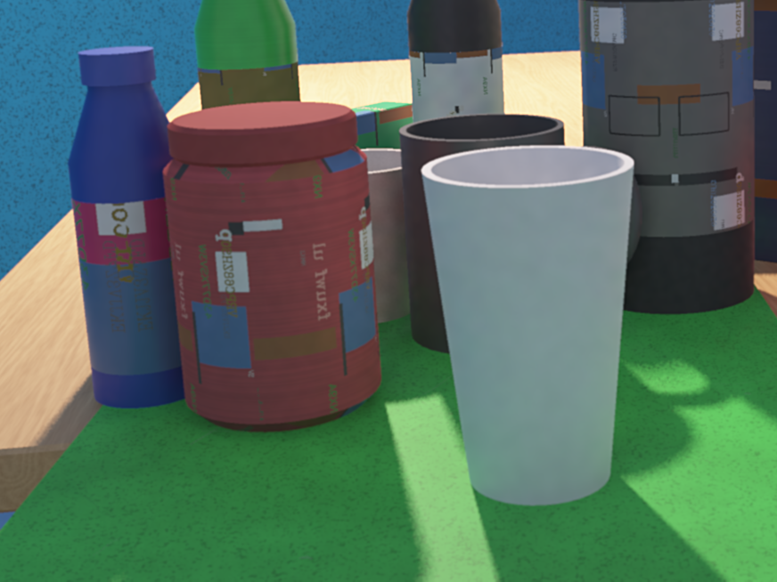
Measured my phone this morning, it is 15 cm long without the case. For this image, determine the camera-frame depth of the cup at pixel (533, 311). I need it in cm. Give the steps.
Physical size ≈ 12.9 cm
Edges: (527, 146), (527, 505)
Size in pixels = 505 − 146 = 359 px
Focal length ≈ 1290 px
Distance from the camera = focal length × physical size / size in pixels = 1290 × 12.9 / 359 = 46.4 cm
